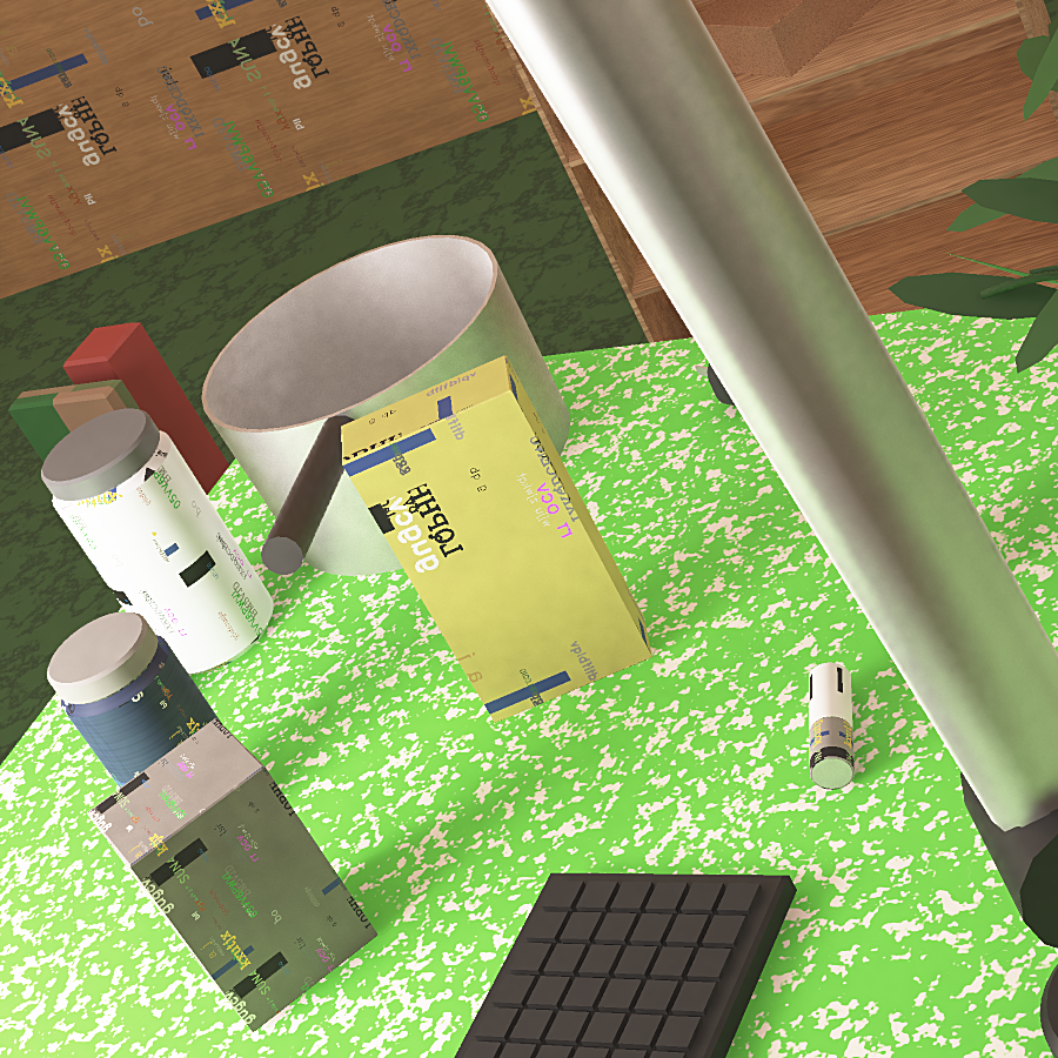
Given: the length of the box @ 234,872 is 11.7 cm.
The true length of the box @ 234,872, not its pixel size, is 11.7 cm.
